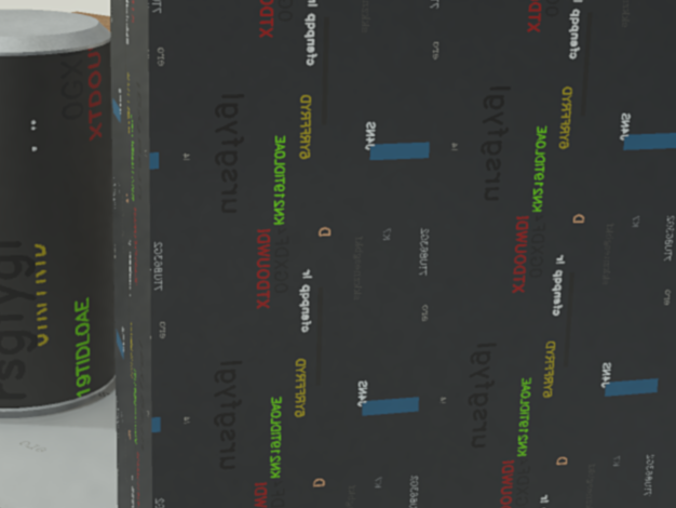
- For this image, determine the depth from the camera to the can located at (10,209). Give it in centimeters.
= 48.1
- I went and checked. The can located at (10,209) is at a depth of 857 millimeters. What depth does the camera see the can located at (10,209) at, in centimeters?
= 85.7
